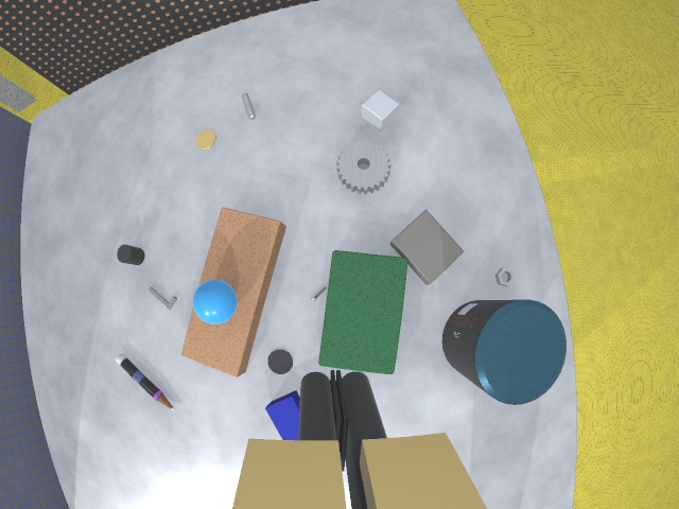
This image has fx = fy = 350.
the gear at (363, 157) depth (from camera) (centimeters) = 33.1
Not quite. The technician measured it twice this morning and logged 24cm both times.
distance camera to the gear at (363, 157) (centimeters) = 24
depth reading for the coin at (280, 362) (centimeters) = 23.5
